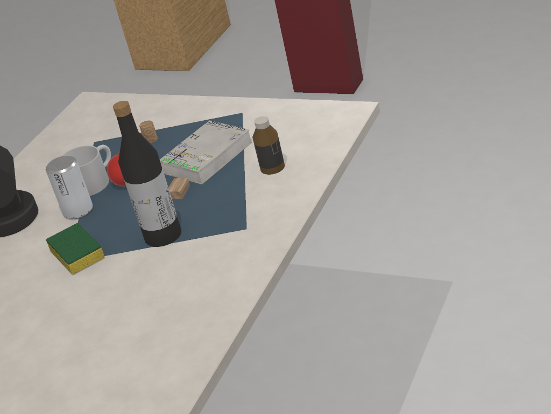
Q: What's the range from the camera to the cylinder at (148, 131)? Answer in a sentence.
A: The camera is separated from the cylinder at (148, 131) by 2.34 m.
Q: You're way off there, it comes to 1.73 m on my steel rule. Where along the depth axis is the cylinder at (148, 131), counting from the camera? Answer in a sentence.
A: Along the camera's viewing axis, the cylinder at (148, 131) is 1.73 m out.
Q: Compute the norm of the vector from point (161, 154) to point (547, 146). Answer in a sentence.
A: Point (161, 154) and point (547, 146) are 1.29 m apart.
